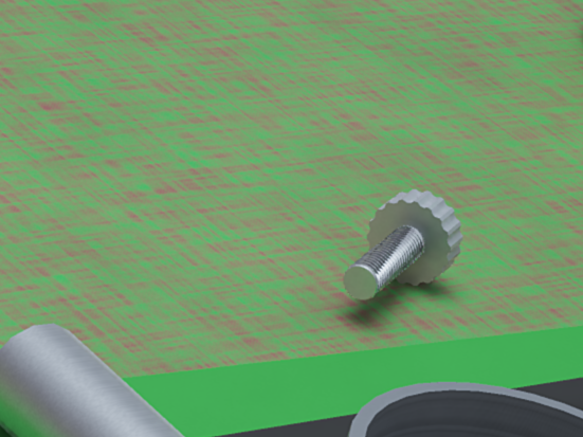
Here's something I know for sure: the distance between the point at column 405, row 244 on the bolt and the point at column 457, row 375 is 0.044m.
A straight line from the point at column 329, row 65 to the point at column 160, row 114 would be 0.085m long.
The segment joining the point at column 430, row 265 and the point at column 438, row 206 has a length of 0.016m.
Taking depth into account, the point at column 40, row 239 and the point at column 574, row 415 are 0.28m apart.
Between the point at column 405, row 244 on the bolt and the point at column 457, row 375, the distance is 0.044m.
